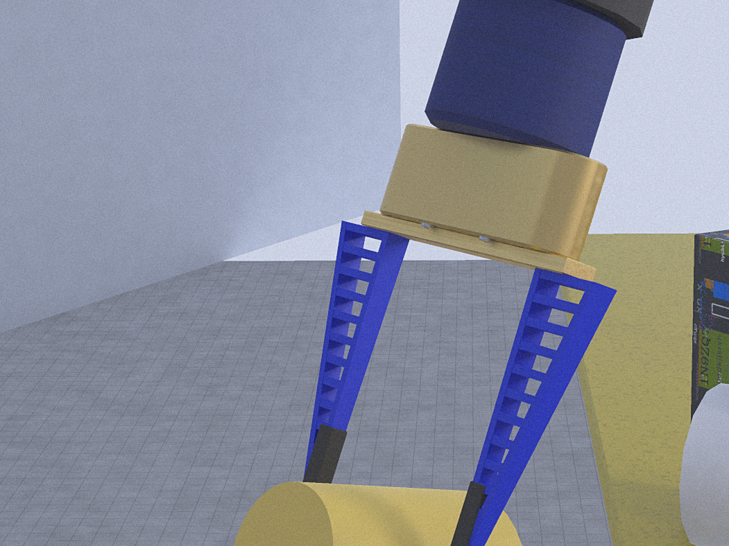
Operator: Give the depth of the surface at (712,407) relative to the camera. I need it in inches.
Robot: Approx. 45.7 in.
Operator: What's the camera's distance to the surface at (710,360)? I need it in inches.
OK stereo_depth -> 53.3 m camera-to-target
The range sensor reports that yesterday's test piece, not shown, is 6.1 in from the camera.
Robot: About 53.3 in, going by the photo. Is 53.3 m a typo?
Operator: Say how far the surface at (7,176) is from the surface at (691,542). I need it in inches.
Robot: Approx. 148 in.
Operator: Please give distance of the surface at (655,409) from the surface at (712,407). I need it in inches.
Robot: Approx. 19.8 in.
